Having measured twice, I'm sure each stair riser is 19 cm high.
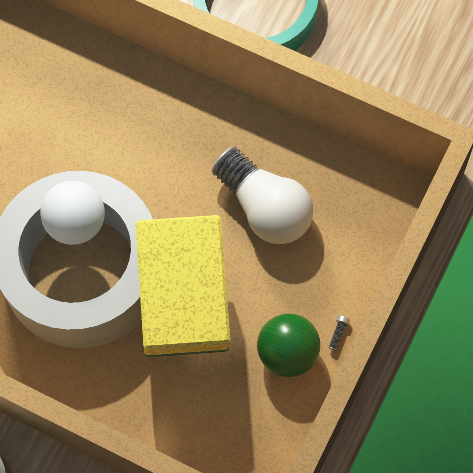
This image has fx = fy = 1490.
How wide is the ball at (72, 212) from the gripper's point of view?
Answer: 4.2 cm.
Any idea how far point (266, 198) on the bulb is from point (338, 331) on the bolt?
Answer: 10.4 cm.
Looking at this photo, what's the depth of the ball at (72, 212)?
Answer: 97.4 cm.
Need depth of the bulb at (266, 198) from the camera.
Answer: 101.3 cm.
